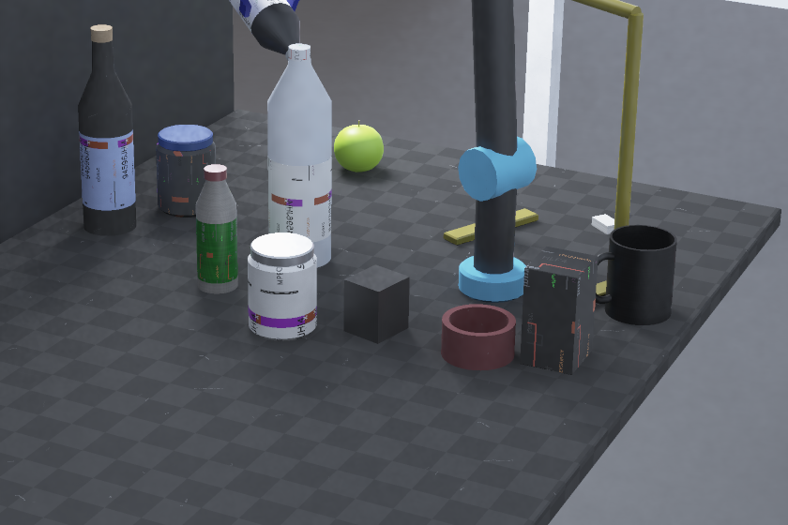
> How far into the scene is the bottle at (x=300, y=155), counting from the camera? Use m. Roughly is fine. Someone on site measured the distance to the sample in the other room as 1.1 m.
2.6 m
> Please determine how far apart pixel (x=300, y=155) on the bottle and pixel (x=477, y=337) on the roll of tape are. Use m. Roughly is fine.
0.4 m
